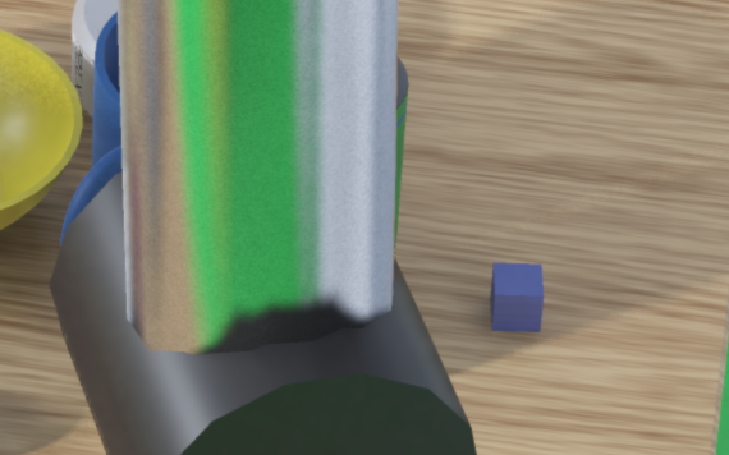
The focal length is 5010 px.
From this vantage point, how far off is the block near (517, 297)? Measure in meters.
roughly 1.76 m

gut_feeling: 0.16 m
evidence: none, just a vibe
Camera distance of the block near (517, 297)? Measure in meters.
roughly 1.76 m

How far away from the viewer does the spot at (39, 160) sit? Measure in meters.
roughly 1.81 m

